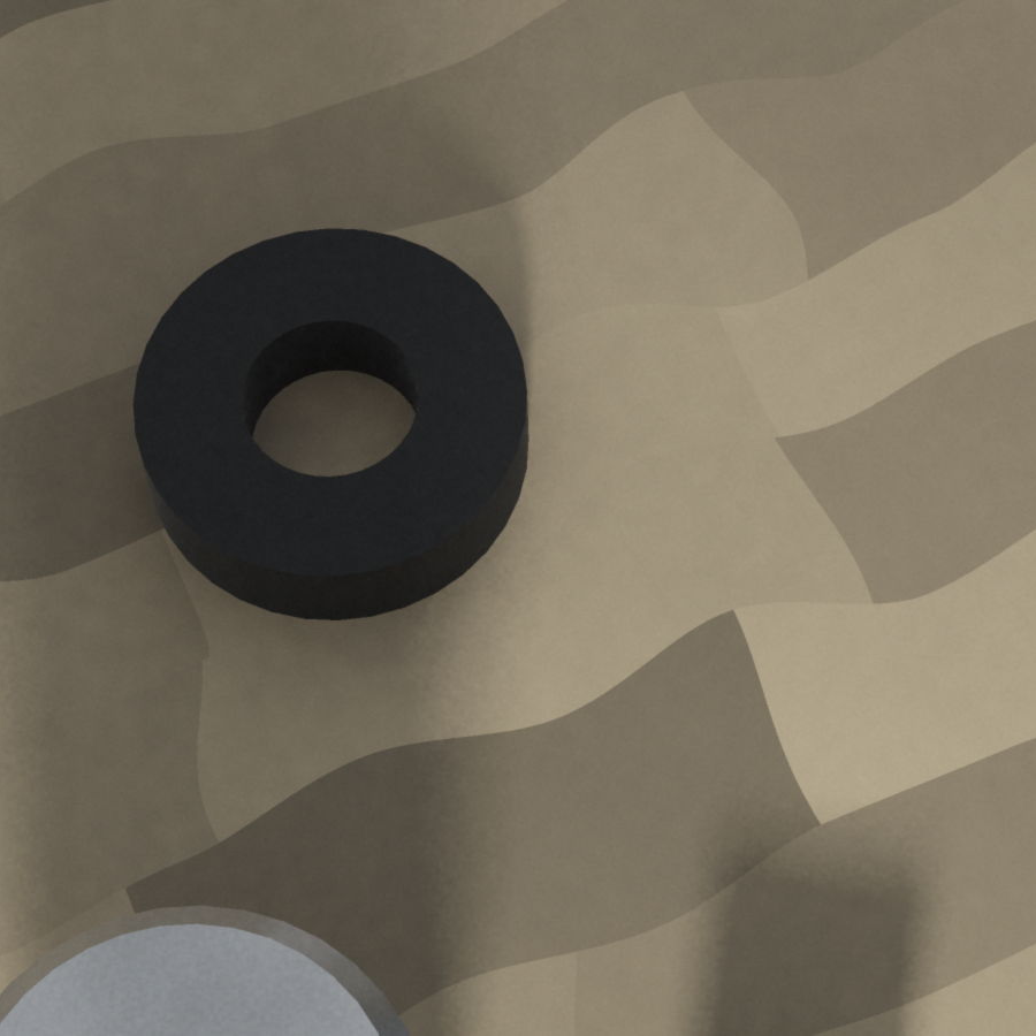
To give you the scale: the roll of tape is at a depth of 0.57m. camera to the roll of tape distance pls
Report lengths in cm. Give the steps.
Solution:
Distance from the camera ≈ 57.0 cm (your figure)
No estimate is needed, so the answer is 57.0 cm.
